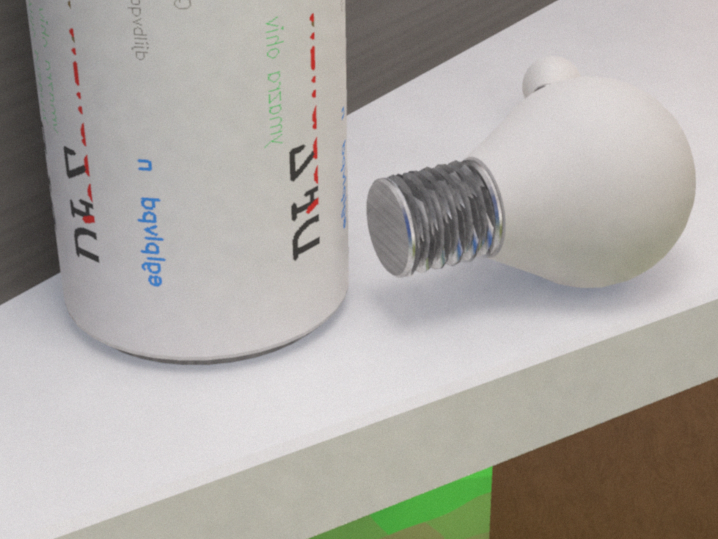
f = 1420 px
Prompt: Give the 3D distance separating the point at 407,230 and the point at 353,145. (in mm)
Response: 125 millimeters

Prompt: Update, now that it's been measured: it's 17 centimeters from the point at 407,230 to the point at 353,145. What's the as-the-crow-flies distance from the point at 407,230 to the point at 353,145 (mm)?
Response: 170 millimeters

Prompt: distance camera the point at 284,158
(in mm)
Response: 439 millimeters

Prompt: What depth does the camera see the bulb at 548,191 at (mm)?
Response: 467 millimeters

